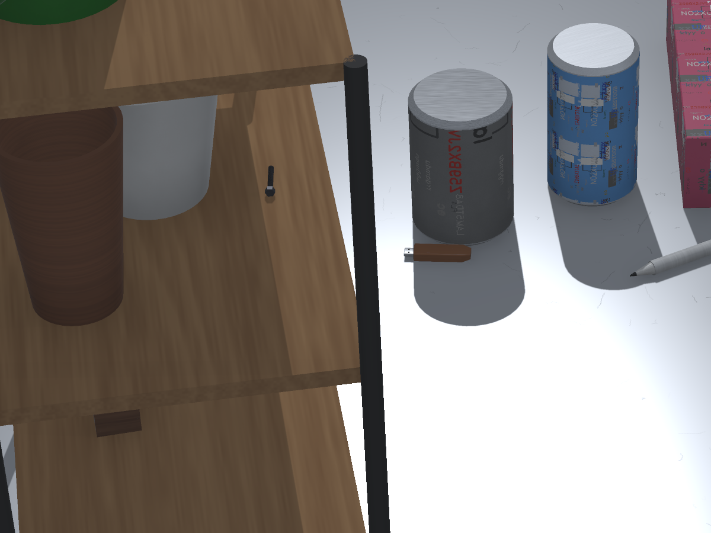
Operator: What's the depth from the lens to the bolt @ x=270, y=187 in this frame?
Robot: 145 cm
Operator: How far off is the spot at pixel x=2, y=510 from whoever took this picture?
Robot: 136 cm
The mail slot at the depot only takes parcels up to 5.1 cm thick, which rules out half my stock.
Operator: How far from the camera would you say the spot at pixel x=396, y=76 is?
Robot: 218 cm
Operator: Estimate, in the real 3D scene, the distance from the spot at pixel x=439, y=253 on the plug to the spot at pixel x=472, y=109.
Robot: 11 cm
